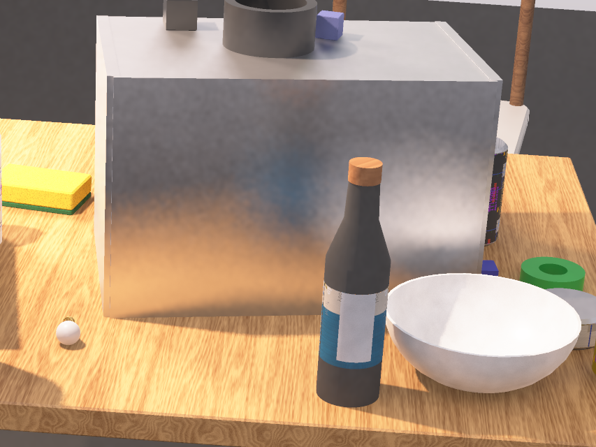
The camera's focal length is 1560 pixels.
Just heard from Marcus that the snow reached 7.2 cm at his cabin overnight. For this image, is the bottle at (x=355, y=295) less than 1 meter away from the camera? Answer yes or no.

no

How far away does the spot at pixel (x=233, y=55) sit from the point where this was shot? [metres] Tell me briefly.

Along the camera's viewing axis, the spot at pixel (x=233, y=55) is 1.6 meters out.

